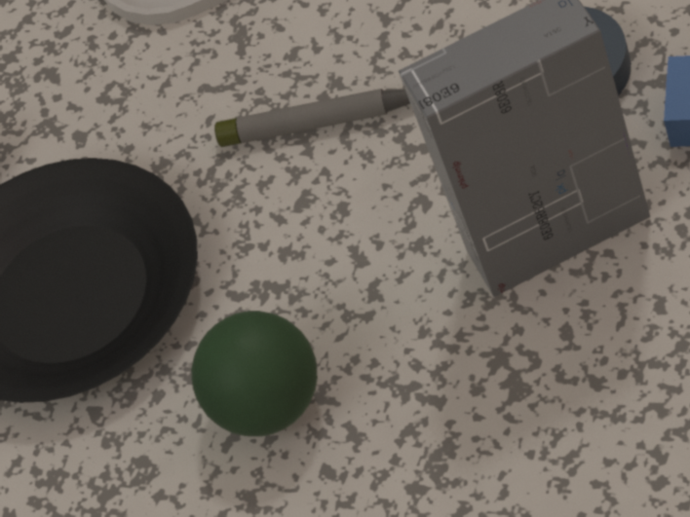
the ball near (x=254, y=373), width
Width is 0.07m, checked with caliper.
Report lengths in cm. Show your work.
True span ≈ 7.0 cm (given)
So the width is 7.0 cm.
